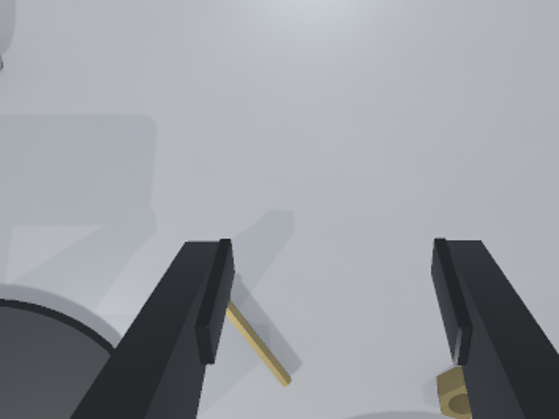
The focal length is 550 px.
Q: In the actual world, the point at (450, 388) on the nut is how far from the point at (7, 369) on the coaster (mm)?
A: 186 millimetres
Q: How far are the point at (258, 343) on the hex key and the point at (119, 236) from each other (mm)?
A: 70 millimetres
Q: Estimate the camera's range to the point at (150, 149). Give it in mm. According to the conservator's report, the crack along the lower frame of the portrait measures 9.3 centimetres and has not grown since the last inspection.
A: 185 millimetres
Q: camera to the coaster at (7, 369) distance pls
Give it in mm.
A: 249 millimetres
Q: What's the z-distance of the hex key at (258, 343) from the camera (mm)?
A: 228 millimetres
